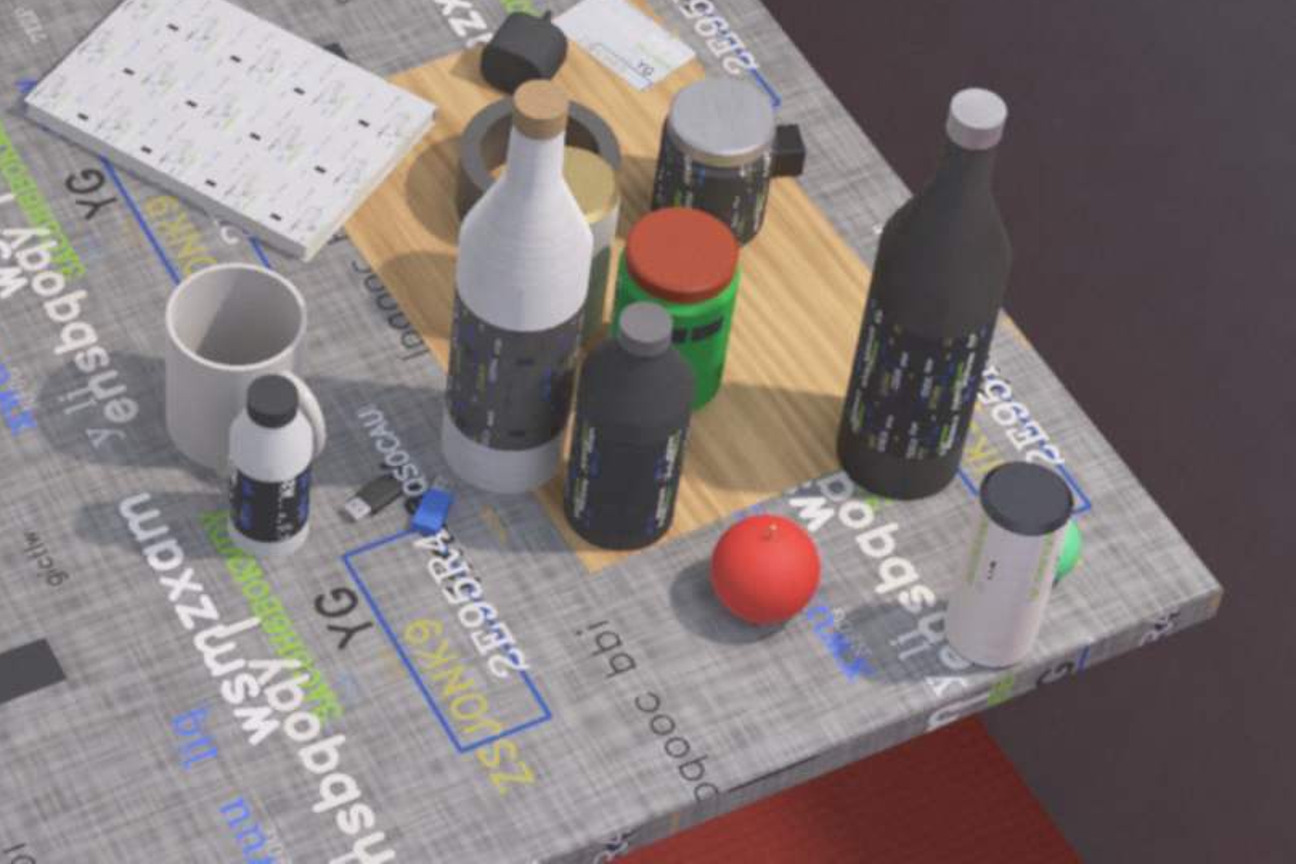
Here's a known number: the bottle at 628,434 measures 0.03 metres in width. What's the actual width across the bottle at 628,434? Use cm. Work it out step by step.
Real size ≈ 3.0 cm (given)
So the width is 3.0 cm.
